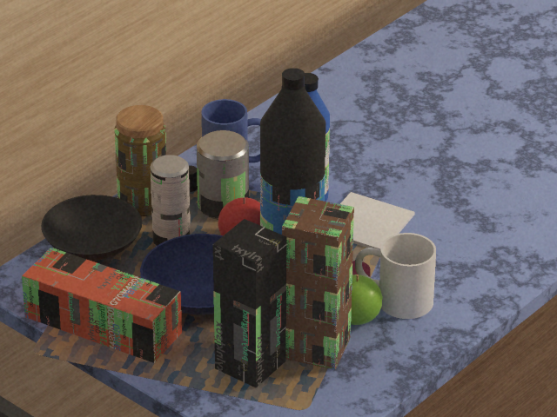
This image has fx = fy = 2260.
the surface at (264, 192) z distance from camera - 3.1 meters
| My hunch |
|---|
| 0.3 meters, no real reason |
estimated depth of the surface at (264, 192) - 3.1 meters
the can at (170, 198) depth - 3.1 meters
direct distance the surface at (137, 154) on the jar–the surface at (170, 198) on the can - 0.1 meters
